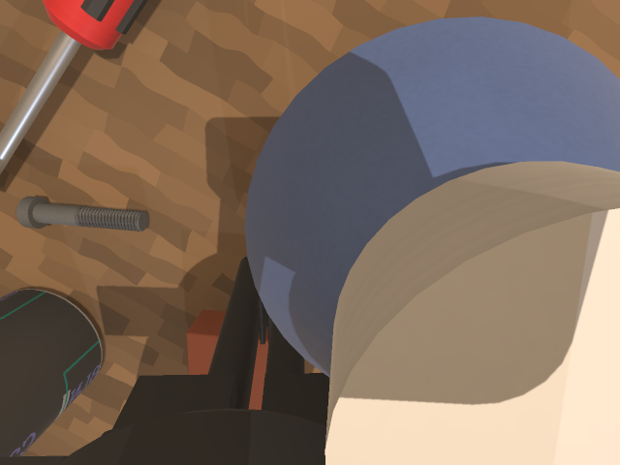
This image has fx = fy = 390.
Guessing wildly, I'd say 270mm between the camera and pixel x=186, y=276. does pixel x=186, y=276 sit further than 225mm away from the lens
Nope.
